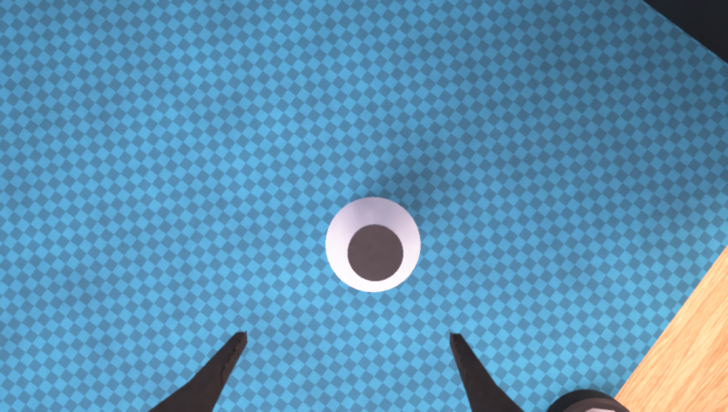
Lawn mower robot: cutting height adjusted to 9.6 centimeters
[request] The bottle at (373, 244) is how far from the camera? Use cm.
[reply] 20.3 cm
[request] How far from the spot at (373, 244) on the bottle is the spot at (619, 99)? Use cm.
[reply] 31.7 cm
